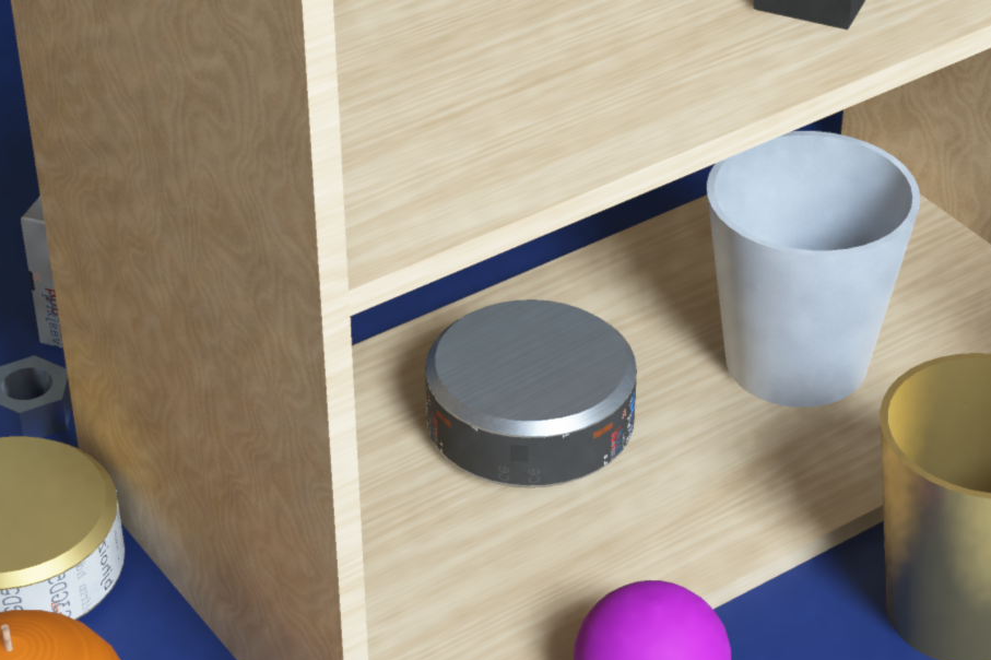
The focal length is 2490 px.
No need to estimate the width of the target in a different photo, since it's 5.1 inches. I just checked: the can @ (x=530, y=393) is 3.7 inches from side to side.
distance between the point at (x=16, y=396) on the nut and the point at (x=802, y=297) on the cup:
14.8 inches
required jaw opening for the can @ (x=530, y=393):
3.7 inches
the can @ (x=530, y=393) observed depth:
43.9 inches
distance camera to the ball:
38.8 inches
